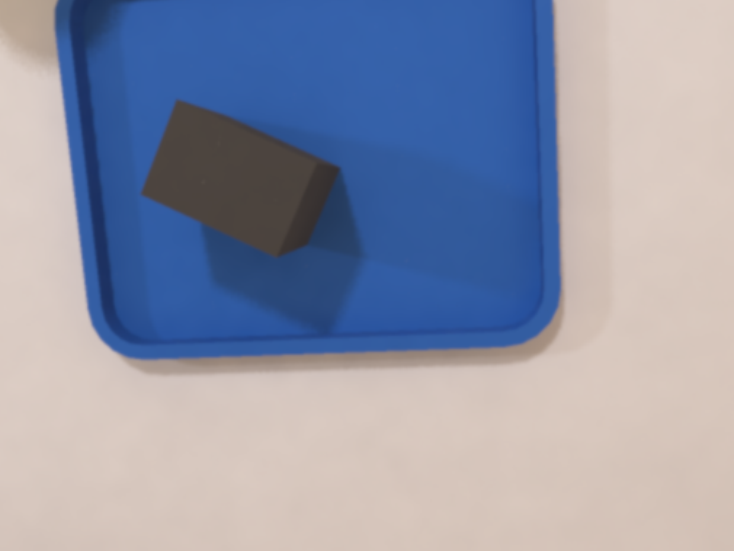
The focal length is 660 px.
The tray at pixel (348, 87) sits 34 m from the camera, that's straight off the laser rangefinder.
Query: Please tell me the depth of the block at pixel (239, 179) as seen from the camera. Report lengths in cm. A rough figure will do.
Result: Around 29 centimetres.
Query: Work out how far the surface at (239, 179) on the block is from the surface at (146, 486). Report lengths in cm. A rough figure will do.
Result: Close to 20 centimetres.
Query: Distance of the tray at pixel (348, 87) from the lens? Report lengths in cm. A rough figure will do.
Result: About 34 centimetres, going by the photo. Is 34 m a typo?
